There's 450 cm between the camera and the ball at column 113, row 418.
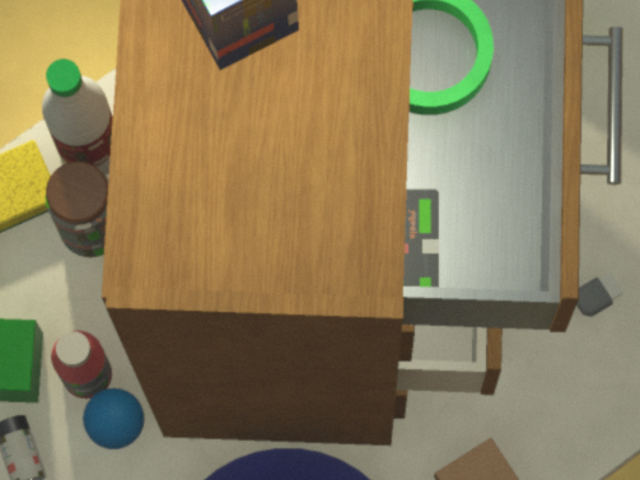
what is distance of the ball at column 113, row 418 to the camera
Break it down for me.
Distance = 450.0 cm, as given
There's nothing to calculate: the depth is 450.0 cm.
